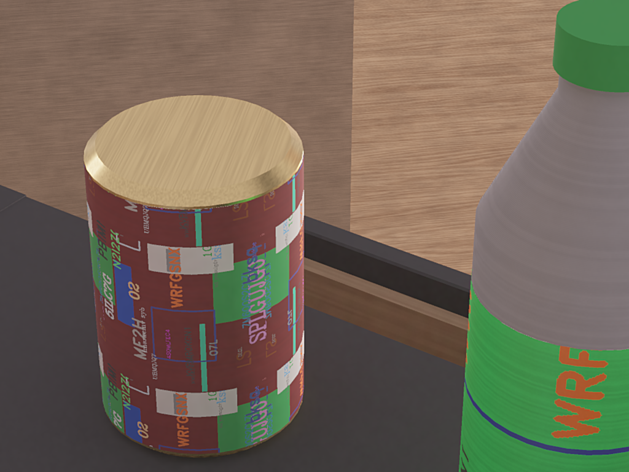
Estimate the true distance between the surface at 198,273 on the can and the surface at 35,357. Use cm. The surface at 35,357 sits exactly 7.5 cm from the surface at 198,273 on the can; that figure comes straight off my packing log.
7.5
